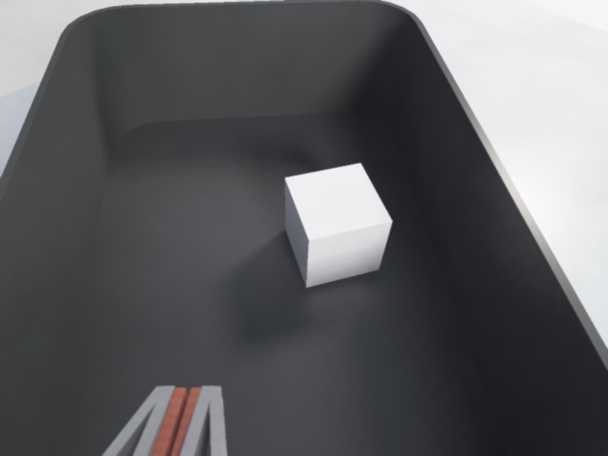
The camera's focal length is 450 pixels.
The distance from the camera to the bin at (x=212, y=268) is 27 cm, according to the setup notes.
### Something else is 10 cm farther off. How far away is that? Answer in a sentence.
That would be 37 cm.

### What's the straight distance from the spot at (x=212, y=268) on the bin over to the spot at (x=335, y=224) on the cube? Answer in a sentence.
I get 8 cm.

